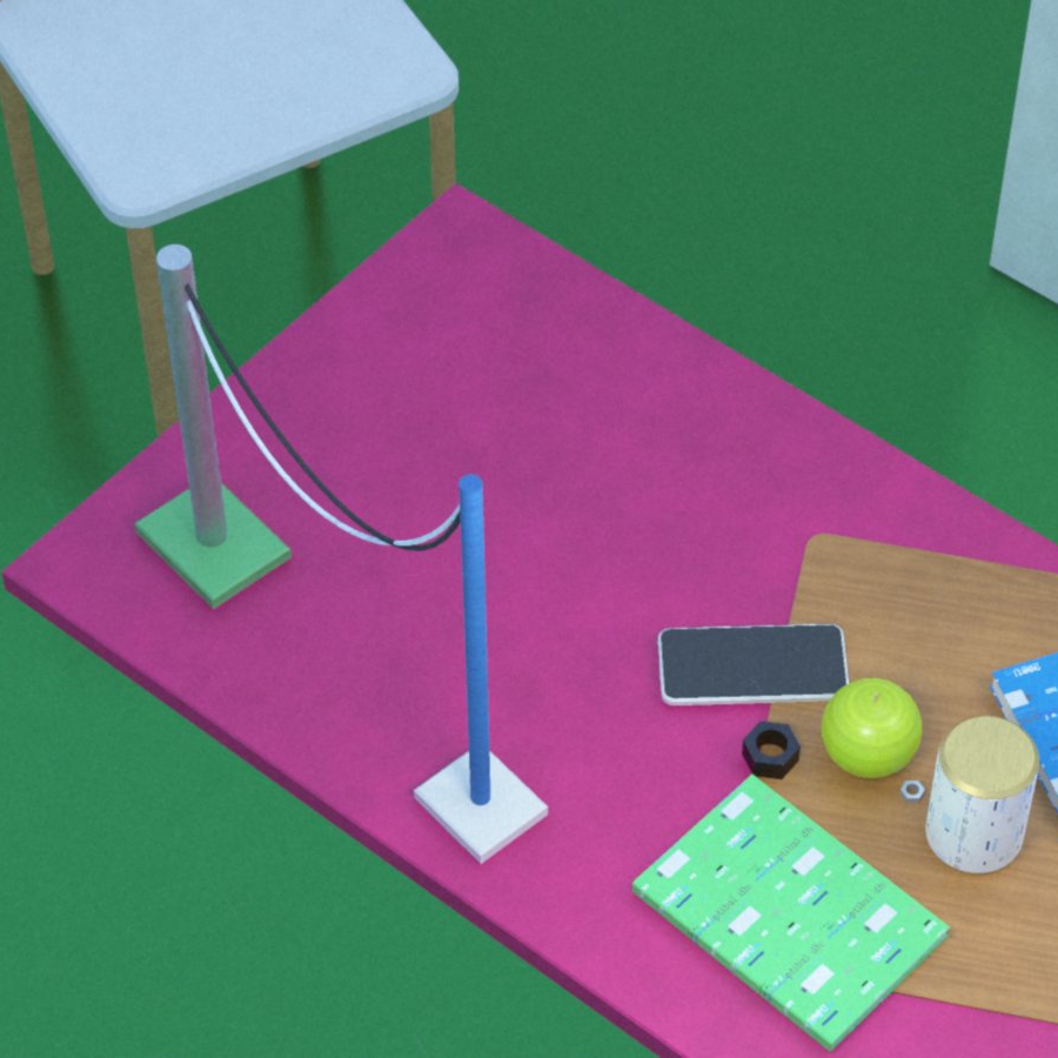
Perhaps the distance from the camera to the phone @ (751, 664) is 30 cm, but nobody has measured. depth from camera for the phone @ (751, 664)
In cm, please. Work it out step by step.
Actual size ~ 14.6 cm
Edges: (660, 667), (846, 662)
Apparent size = sqrt((846 - 660)**2 + (667 - 662)**2) = 186 px
Focal length ~ 3190 px
Depth = focal length * actual size / apparent size = 3190 * 14.6 / 186 = 250.4 cm
